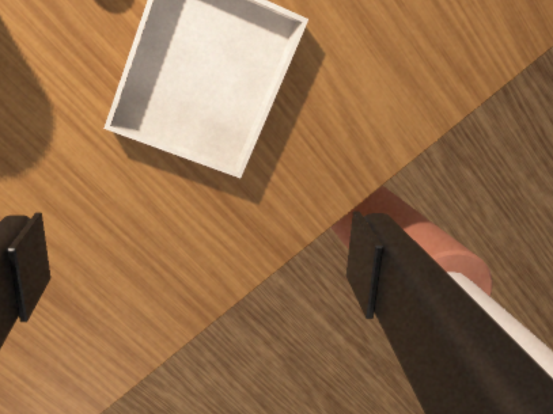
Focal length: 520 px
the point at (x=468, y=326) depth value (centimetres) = 7.5
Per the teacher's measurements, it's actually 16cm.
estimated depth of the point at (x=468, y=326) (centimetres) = 16
